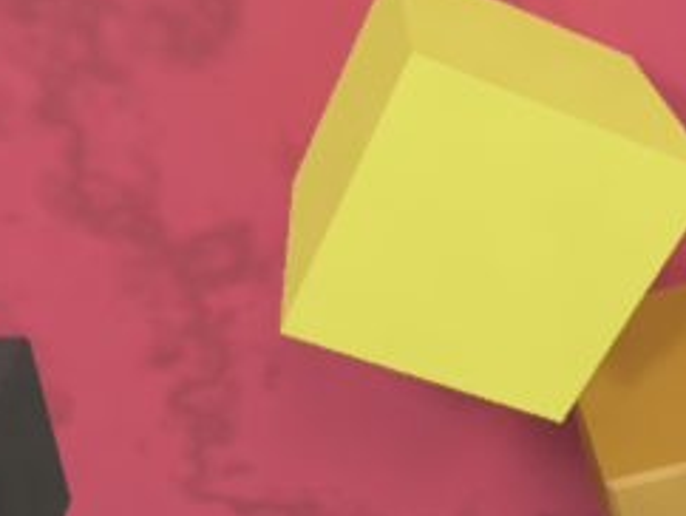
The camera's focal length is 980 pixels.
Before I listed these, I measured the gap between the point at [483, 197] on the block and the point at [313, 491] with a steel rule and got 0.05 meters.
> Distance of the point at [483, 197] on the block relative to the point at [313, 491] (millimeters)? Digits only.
50
